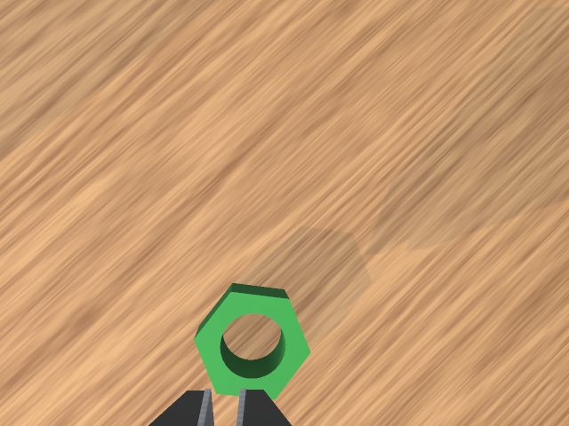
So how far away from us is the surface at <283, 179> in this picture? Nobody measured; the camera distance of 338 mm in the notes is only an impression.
Looks like 150 mm.
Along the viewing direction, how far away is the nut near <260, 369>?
Around 139 mm.
